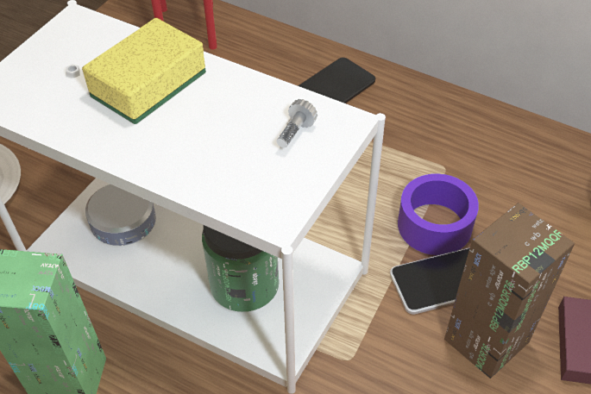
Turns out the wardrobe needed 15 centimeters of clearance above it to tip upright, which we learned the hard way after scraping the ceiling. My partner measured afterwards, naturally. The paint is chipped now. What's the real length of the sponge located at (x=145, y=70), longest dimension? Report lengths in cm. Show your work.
Depth ≈ 77.8 cm
Endpoints: (100, 102), (188, 36)
Apparent size = sqrt((188 - 100)^2 + (102 - 36)^2) = 110 px
Focal length ≈ 770 px
True size = depth * apparent size / focal length = 77.8 * 110 / 770 = 11.1 cm
